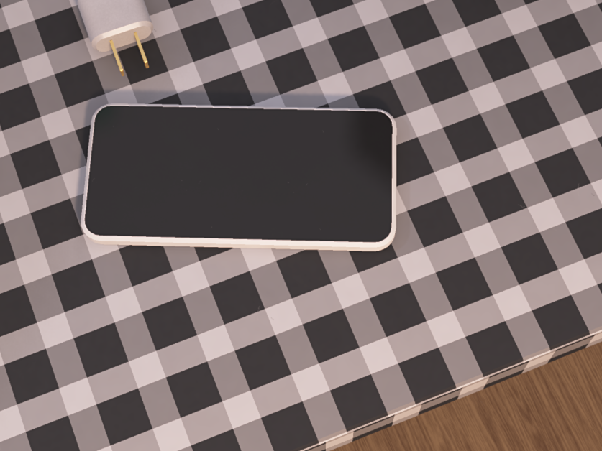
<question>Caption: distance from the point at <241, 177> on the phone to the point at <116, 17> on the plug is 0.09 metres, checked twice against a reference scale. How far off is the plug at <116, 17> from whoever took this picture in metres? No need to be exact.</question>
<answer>0.53 metres</answer>
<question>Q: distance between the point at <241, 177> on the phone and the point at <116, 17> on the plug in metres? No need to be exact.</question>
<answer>0.09 metres</answer>
